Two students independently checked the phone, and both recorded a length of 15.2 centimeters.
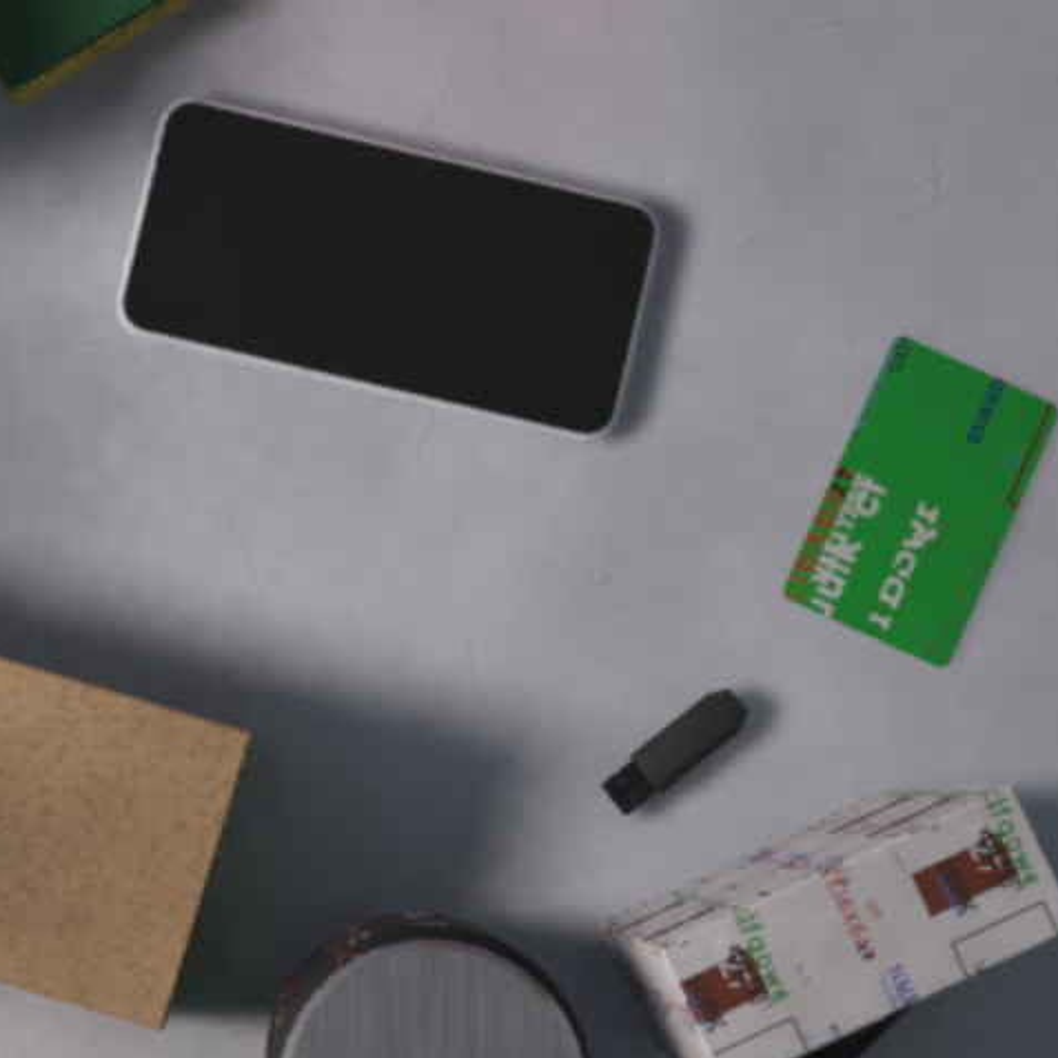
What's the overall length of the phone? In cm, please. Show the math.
Actual size = 15.2 cm (your figure)
So the length is 15.2 cm.
